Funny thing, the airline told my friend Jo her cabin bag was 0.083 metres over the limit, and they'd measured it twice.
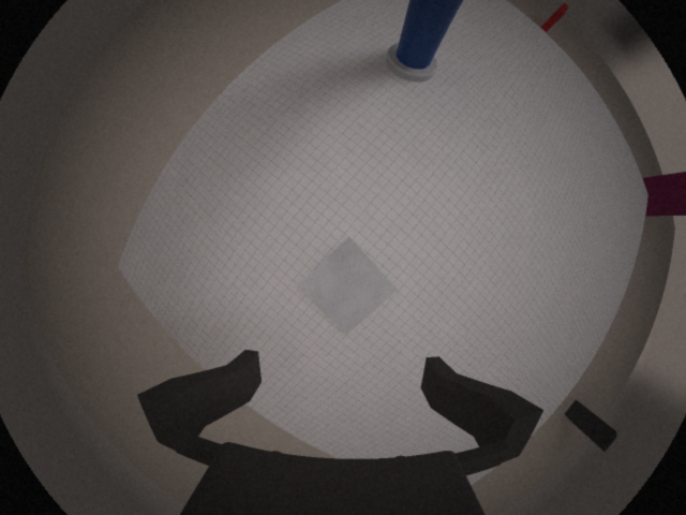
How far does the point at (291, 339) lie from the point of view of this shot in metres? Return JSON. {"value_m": 0.342}
